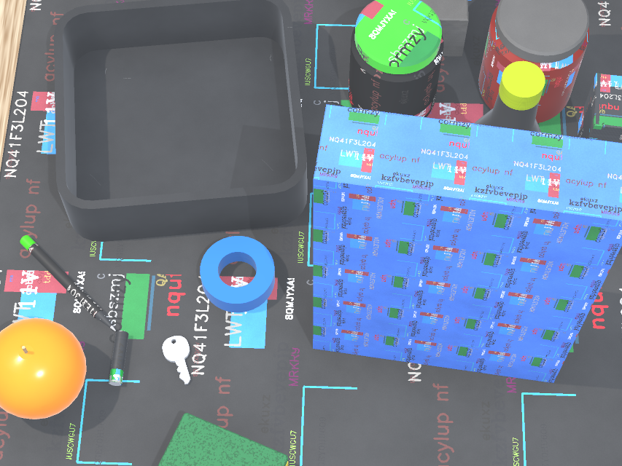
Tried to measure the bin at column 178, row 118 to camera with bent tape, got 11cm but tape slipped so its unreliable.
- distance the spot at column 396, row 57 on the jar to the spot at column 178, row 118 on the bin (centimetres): 21.3
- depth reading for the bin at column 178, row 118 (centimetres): 116.6
